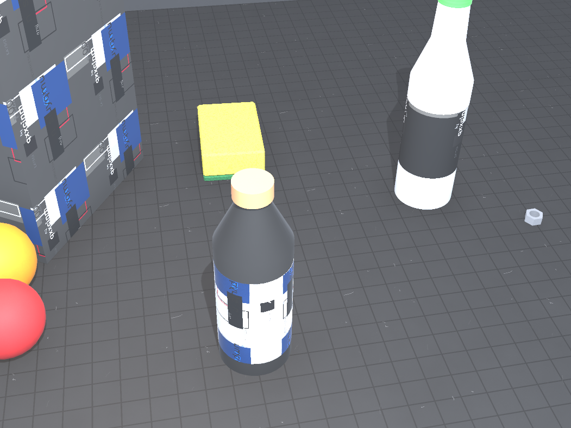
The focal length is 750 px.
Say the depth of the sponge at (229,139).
about 81 centimetres

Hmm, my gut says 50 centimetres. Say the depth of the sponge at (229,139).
about 81 centimetres

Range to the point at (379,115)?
about 91 centimetres

